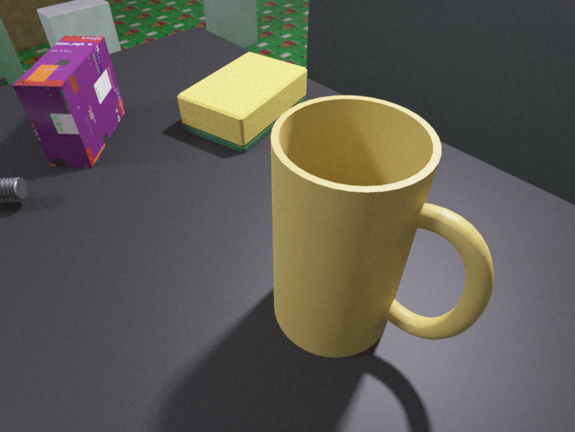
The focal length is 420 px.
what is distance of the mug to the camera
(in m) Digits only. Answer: 0.153
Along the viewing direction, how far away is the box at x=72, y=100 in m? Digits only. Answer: 0.301
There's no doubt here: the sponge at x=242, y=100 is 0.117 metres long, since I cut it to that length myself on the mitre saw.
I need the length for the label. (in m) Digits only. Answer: 0.117
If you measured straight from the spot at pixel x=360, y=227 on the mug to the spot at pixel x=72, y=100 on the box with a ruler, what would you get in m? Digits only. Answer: 0.247
